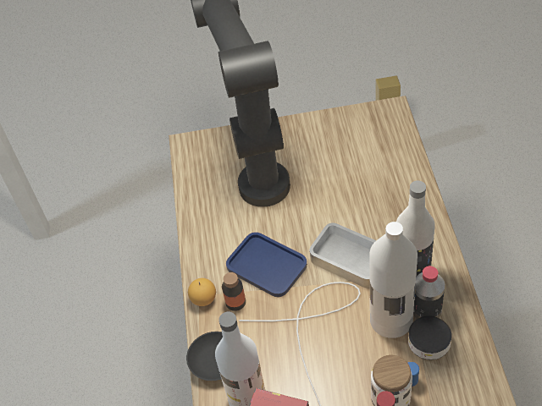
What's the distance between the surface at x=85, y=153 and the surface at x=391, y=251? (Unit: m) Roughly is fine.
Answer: approximately 2.1 metres
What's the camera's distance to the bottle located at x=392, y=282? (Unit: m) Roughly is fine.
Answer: approximately 1.6 metres
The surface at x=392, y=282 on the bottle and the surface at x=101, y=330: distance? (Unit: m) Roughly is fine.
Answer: approximately 1.6 metres
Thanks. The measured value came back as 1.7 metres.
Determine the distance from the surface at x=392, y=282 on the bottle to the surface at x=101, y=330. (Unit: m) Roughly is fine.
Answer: 1.7 metres
